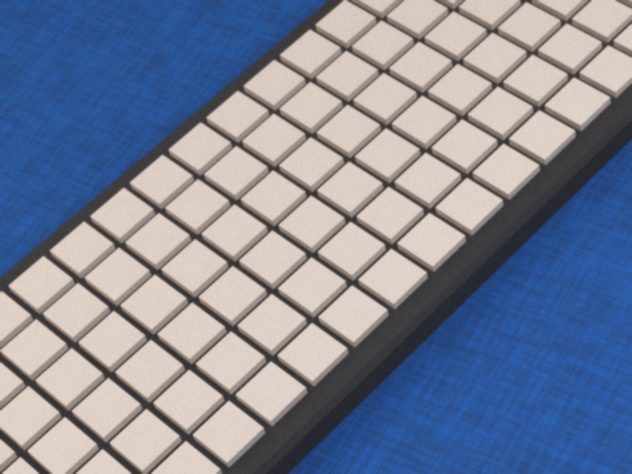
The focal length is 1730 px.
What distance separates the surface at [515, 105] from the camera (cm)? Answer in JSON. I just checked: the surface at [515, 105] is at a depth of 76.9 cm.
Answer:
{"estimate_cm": 76.9}
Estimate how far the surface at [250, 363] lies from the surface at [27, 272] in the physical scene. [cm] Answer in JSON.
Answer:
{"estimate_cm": 11.7}
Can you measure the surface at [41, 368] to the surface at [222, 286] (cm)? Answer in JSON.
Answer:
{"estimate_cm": 8.3}
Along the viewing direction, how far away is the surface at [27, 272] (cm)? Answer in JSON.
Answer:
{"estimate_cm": 75.7}
